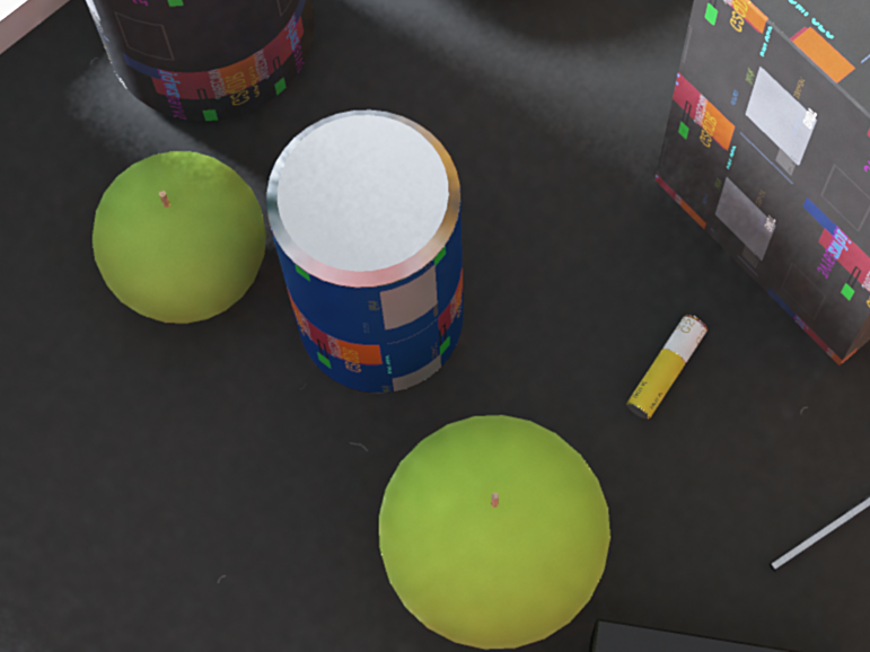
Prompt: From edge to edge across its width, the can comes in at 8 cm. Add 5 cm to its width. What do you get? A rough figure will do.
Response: 13 cm

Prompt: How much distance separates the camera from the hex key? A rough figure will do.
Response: 84 cm

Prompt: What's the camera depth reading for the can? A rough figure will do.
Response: 74 cm

